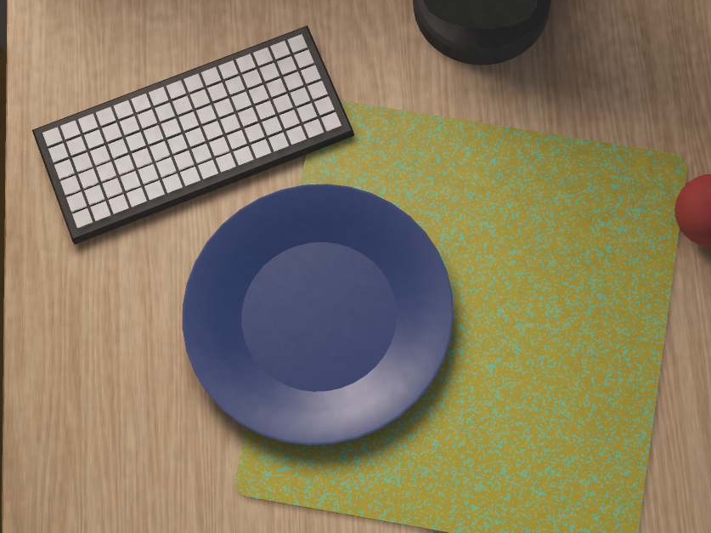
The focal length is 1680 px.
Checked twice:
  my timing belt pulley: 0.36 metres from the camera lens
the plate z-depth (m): 1.64
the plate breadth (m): 0.26
